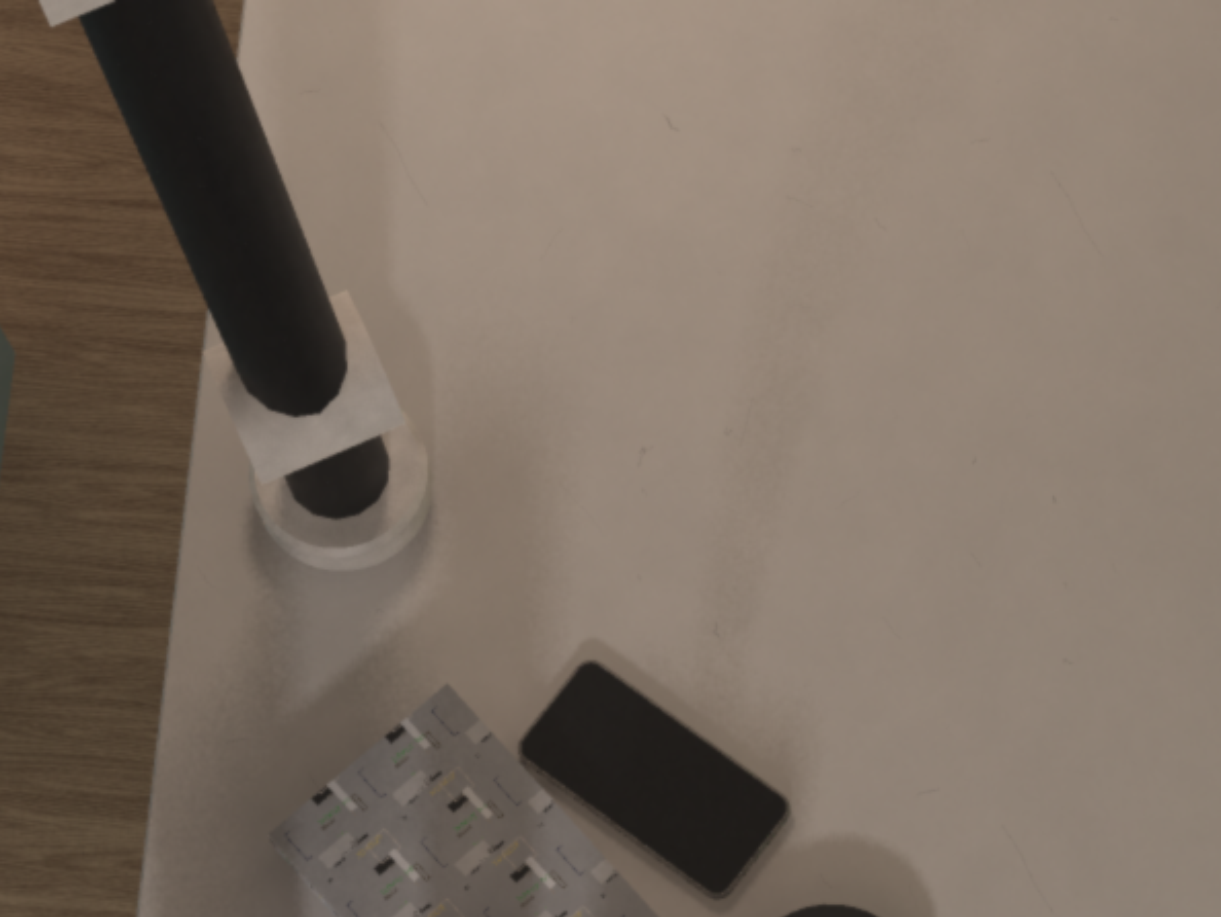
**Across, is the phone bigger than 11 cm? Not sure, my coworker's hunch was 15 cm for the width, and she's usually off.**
No

